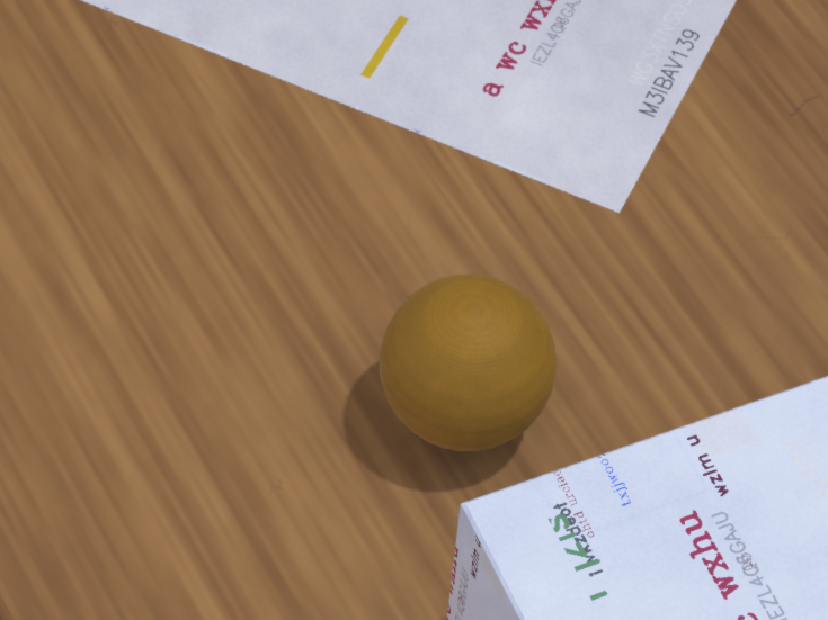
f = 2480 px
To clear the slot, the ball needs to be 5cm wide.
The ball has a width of 4cm.
